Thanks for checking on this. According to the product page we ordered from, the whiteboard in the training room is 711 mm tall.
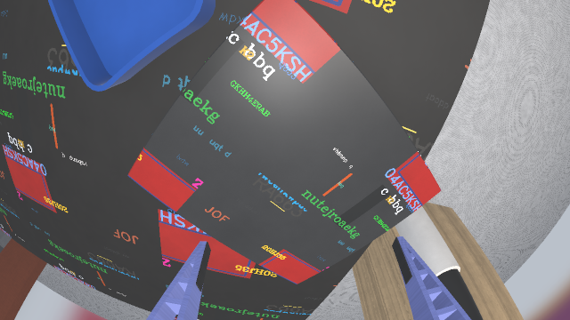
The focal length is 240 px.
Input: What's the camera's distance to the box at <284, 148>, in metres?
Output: 0.158 m.
